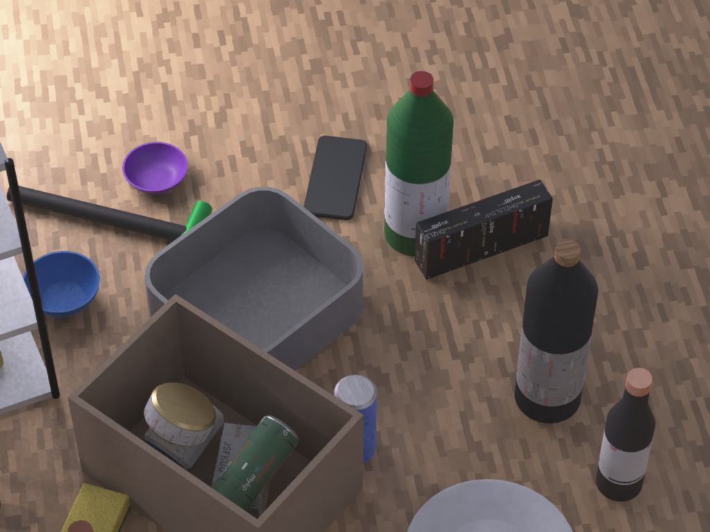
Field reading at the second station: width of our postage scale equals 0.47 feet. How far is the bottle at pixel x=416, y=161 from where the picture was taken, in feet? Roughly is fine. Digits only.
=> 9
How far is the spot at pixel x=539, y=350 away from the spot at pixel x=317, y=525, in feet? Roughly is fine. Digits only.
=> 1
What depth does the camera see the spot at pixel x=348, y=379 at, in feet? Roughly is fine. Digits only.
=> 8
